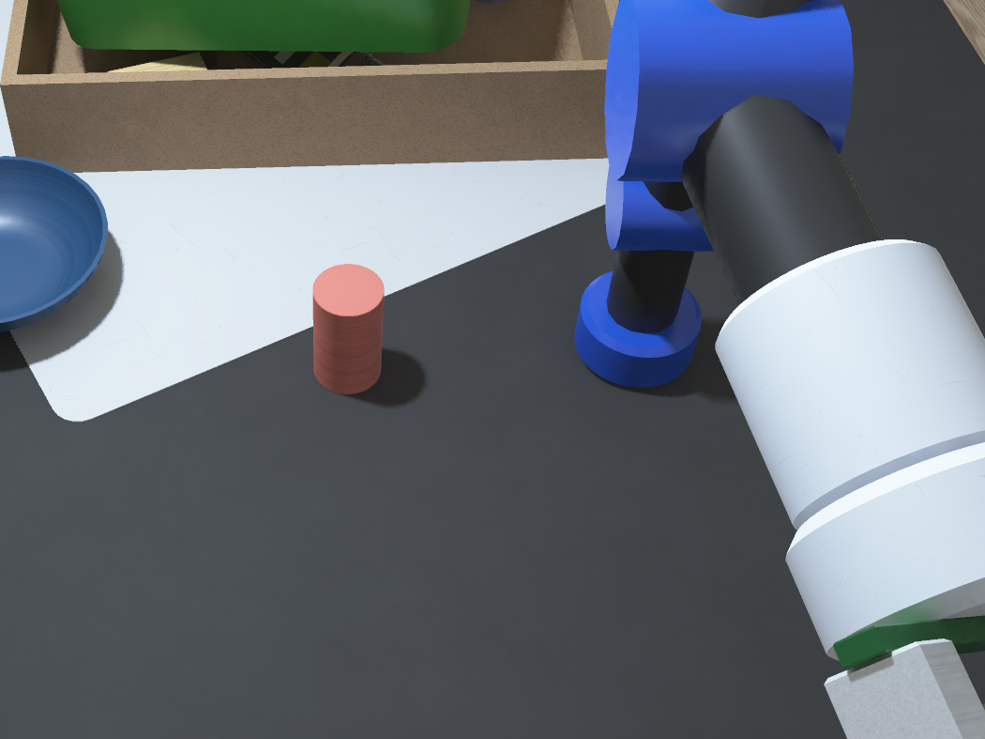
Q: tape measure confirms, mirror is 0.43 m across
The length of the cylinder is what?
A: Approximately 0.077 m.
